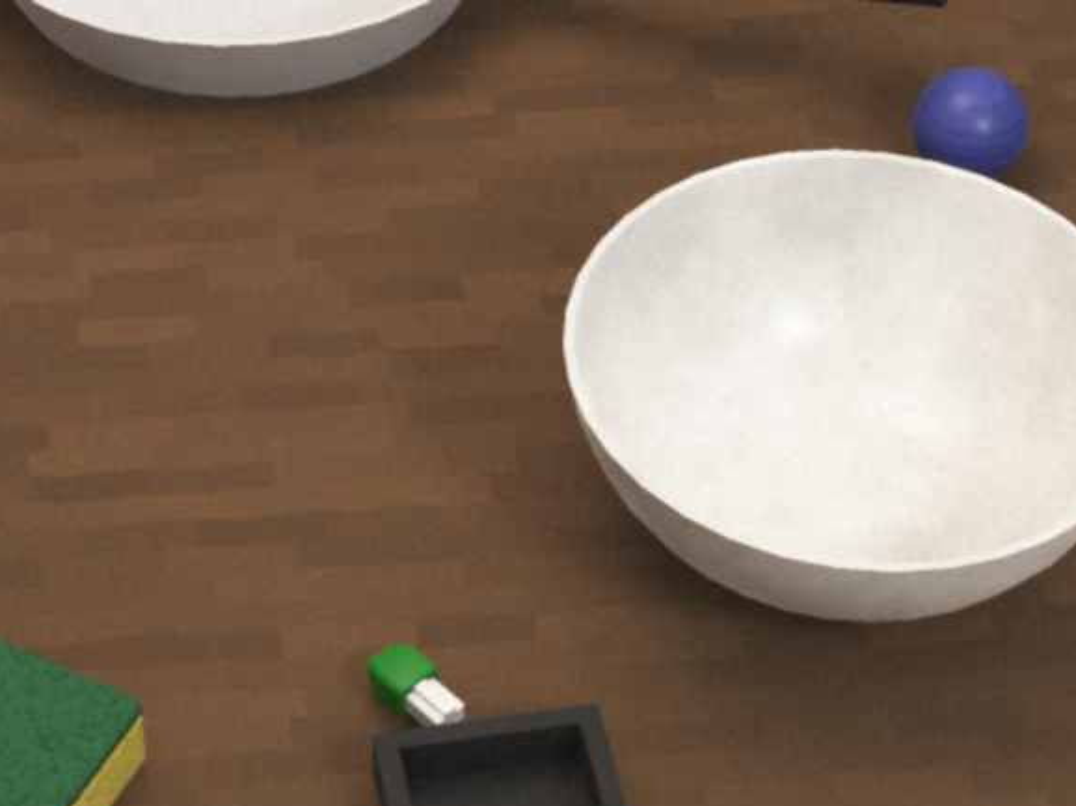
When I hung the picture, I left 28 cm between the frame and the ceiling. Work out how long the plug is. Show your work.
Depth ~ 101.8 cm
Endpoints: (375, 655), (450, 721)
Size in pixels = sqrt((450 - 375)**2 + (721 - 655)**2) = 100 px
Focal length ~ 3210 px
Actual size = depth * size in pixels / focal length = 101.8 * 100 / 3210 = 3.2 cm
